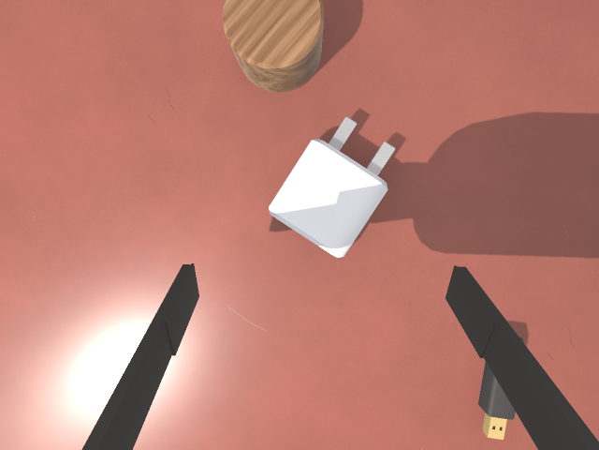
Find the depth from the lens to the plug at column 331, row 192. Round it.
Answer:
The depth at the plug at column 331, row 192 is 0.15 m.
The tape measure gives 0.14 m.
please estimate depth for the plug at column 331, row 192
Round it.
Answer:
The plug at column 331, row 192 sits 0.14 m from the camera.
